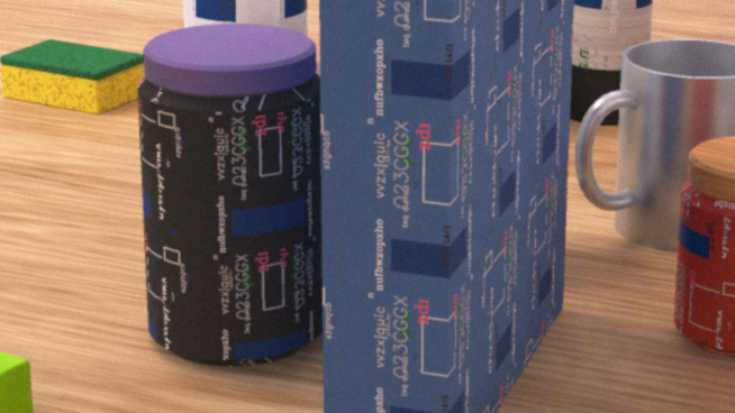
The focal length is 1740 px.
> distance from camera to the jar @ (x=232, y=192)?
~31.5 in
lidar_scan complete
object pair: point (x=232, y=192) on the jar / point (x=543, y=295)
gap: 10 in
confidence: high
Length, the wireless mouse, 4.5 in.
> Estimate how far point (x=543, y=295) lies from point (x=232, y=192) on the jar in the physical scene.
10 in
